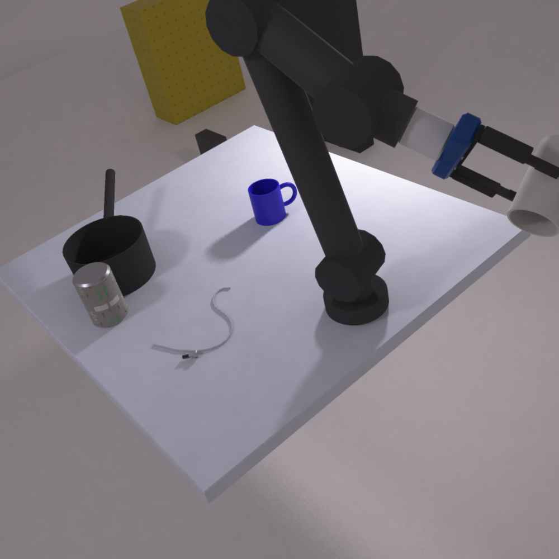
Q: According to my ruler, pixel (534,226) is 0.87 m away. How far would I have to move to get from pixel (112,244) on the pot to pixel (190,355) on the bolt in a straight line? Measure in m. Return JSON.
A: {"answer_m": 0.424}
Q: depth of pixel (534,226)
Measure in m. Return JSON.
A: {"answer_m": 0.87}
